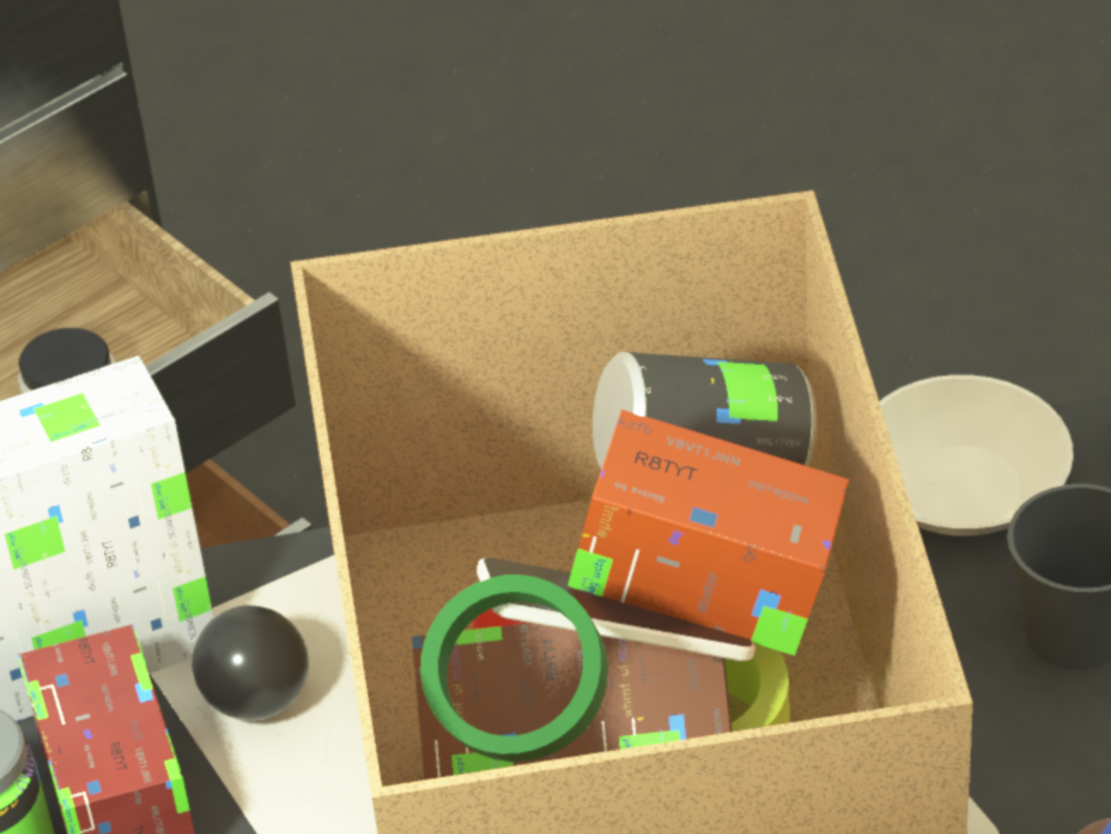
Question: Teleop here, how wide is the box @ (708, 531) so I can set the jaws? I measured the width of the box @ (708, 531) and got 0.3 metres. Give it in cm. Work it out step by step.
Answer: Real size: about 30.0 cm (from the question)
Answer: 30.0 cm
